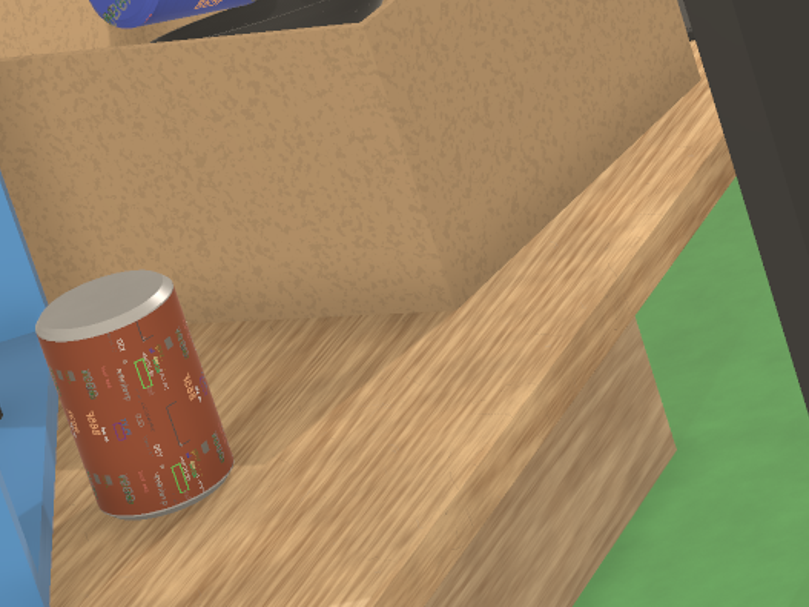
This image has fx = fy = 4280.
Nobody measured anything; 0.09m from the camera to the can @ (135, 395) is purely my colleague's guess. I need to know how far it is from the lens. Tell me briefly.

Estimated at 2.16m.

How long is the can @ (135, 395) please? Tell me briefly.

Around 0.13m long.

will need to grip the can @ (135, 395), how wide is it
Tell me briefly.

Maybe 0.07m.

